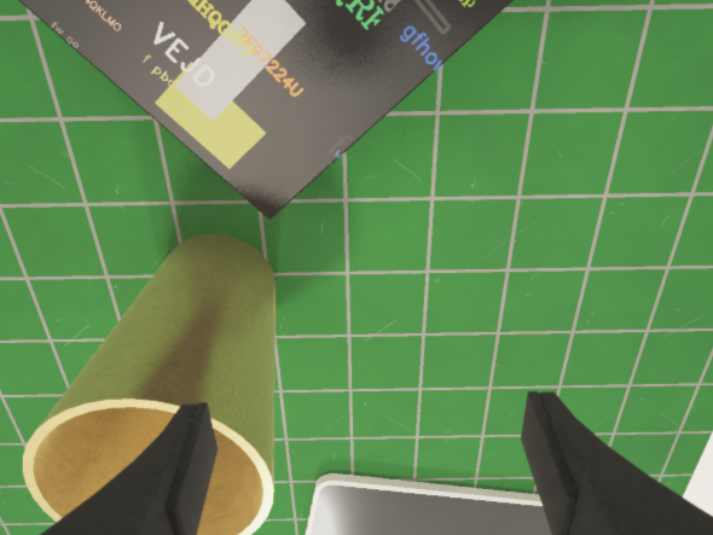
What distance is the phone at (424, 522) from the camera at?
It's roughly 361 mm from the lens.
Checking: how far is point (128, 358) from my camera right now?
It's about 176 mm away.
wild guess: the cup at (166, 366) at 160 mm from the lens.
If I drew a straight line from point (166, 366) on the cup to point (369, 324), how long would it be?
Approximately 132 mm.
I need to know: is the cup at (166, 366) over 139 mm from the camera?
Yes.
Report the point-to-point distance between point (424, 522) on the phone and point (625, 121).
Somewhere around 260 mm.
